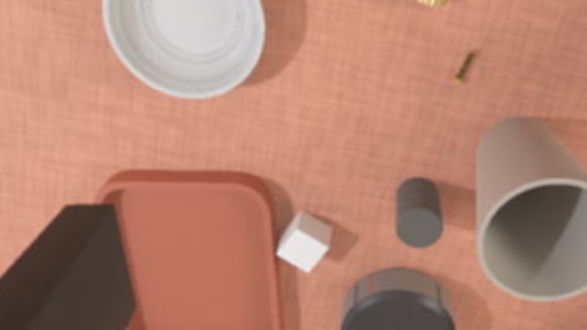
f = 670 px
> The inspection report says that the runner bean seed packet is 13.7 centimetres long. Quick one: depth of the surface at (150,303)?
approximately 53 centimetres
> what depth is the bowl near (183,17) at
approximately 42.1 centimetres
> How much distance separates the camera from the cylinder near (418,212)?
approximately 41.6 centimetres
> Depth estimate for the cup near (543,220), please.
approximately 40.7 centimetres
